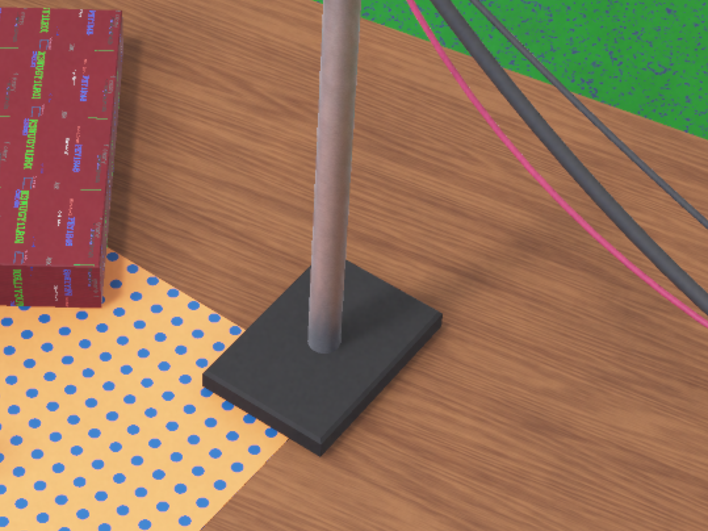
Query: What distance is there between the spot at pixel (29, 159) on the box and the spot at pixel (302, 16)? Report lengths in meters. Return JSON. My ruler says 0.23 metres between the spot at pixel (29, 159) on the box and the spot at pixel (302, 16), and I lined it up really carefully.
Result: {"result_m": 0.23}
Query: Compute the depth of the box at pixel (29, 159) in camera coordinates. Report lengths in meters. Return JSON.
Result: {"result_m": 1.43}
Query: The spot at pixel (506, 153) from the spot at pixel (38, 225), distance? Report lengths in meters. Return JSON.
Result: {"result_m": 0.29}
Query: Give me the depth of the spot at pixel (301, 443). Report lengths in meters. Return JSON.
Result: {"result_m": 1.34}
